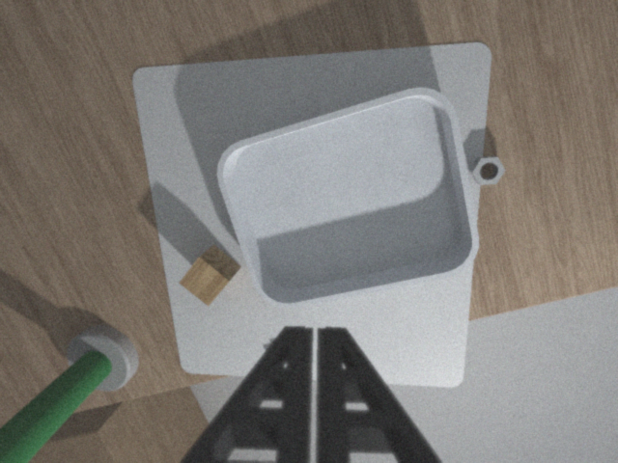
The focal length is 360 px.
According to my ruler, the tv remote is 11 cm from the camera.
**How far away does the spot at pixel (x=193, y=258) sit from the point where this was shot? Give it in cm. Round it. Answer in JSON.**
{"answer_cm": 43}

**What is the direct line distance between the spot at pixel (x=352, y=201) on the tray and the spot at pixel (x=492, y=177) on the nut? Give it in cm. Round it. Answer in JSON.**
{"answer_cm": 14}

